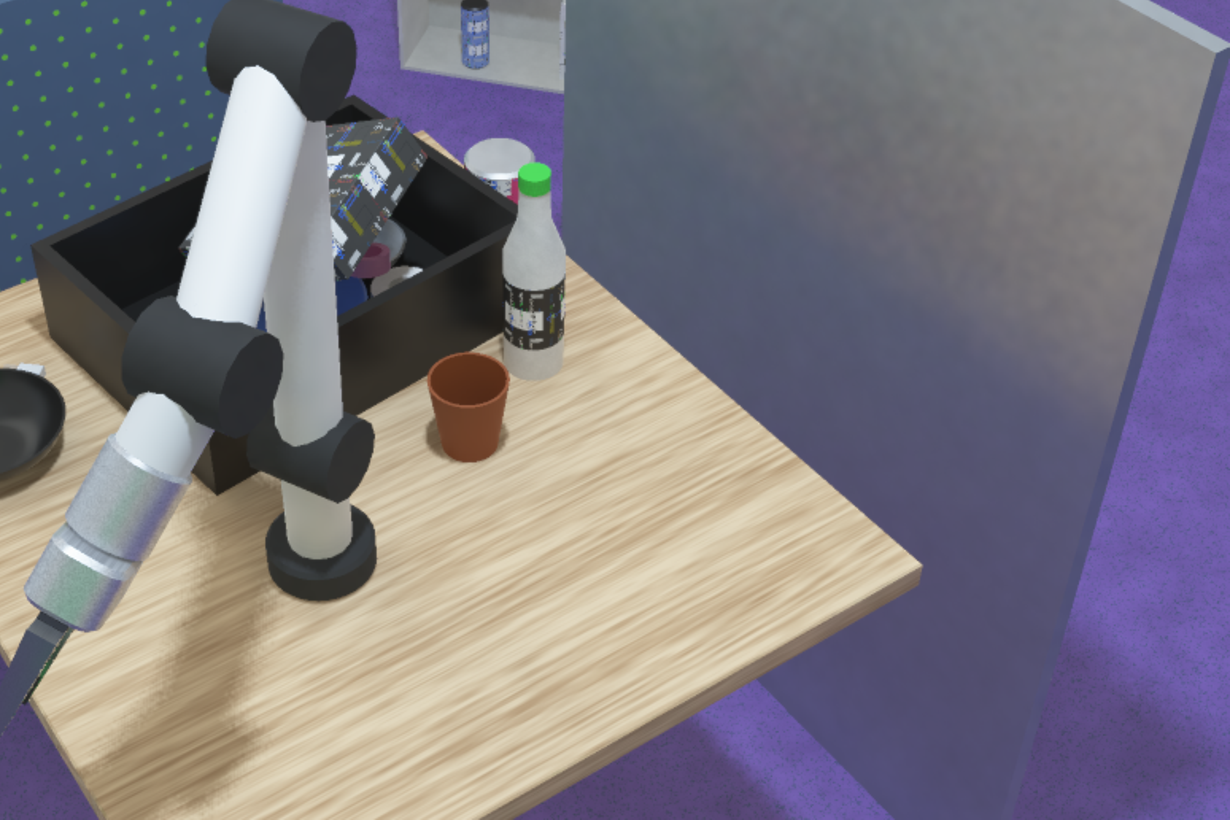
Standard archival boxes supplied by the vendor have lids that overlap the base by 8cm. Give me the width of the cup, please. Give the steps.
Depth ~ 169.7 cm
Edge pixels: (433, 407), (504, 407)
Size in the image = 504 - 433 = 71 px
Focal length ~ 1860 px
True size = depth * size in the image / focal length = 169.7 * 71 / 1860 = 6.5 cm
